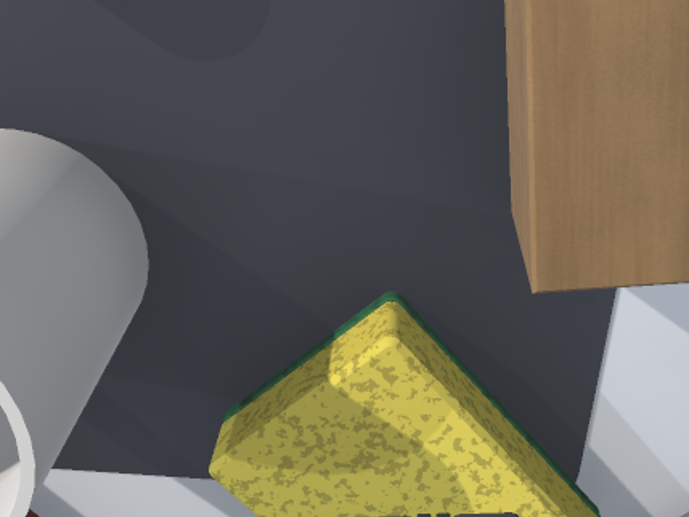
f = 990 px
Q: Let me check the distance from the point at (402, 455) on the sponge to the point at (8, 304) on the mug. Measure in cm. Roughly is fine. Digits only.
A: 12
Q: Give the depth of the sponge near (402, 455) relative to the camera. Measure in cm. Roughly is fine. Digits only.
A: 29
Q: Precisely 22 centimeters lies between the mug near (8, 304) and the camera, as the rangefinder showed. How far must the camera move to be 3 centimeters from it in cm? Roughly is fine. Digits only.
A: 19
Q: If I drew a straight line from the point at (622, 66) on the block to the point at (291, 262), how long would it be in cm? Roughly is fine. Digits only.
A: 12
